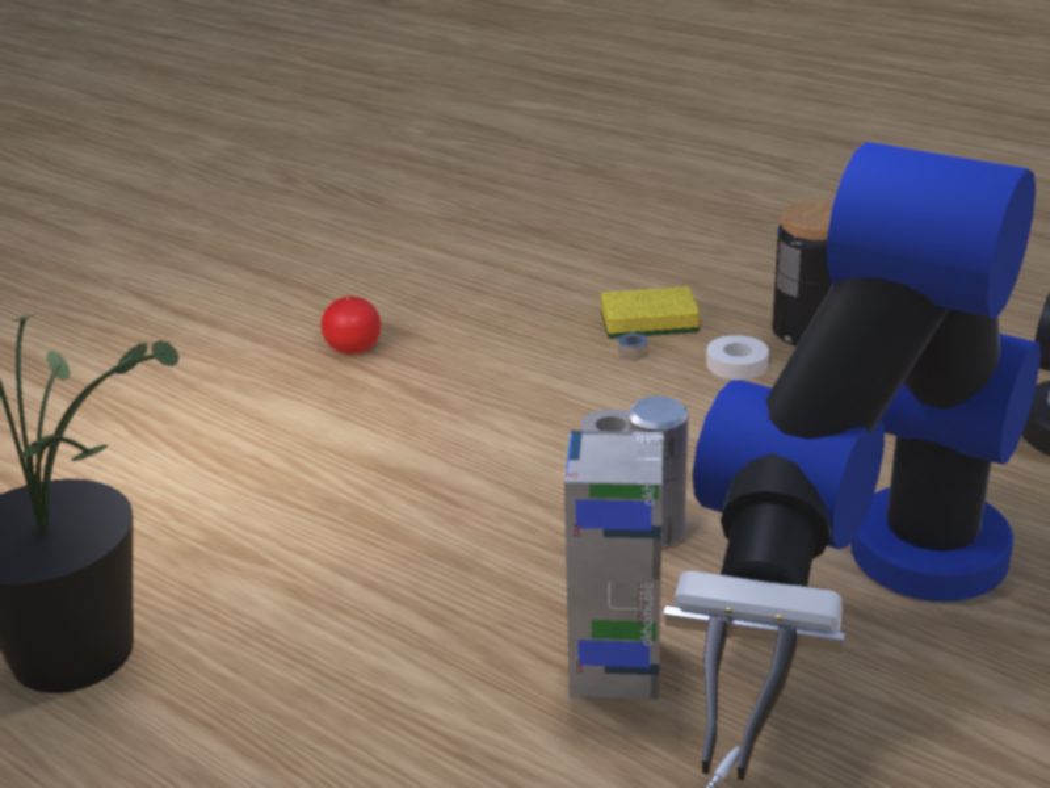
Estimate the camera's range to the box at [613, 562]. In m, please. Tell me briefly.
Around 1.041 m.
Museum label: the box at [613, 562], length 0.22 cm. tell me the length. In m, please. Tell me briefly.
It looks closer to 0.216 m, so I'd double-check that 0.22 cm.
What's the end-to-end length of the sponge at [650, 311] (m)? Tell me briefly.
It comes to about 0.11 m.
